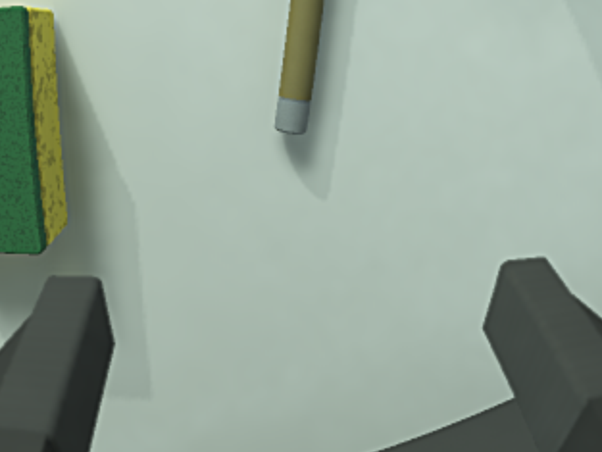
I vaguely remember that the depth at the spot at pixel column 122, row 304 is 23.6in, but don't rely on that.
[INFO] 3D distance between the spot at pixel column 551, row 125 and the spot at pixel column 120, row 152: 7.7in.
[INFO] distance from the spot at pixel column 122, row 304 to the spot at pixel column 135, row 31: 4.9in.
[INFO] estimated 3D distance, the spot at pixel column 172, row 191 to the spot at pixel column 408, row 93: 4.3in.
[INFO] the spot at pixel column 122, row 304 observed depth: 9.7in.
